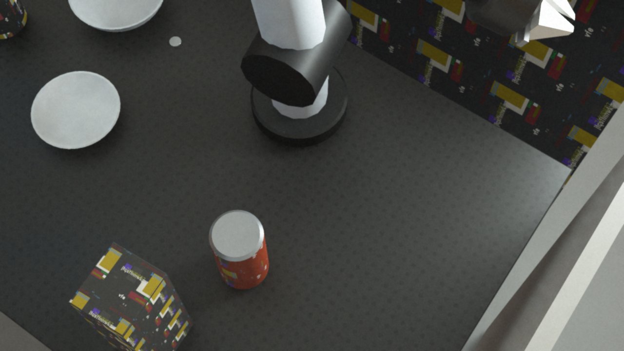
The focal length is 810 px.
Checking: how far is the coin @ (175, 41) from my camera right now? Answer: 122.6 centimeters
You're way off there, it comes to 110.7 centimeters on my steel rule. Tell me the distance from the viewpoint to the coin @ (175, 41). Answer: 110.7 centimeters
